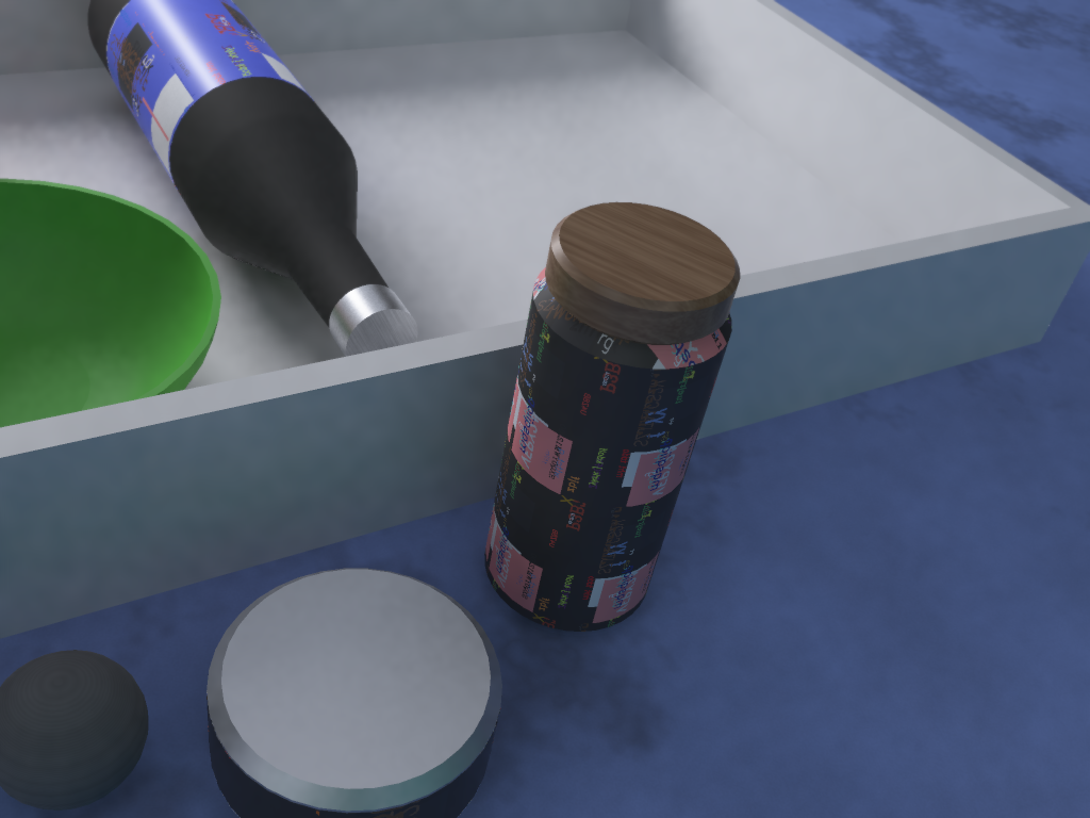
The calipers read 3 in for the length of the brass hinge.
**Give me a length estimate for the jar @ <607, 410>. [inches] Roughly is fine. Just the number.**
6

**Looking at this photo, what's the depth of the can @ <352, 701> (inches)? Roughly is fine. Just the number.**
13

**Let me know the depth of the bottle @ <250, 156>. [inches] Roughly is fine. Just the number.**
19

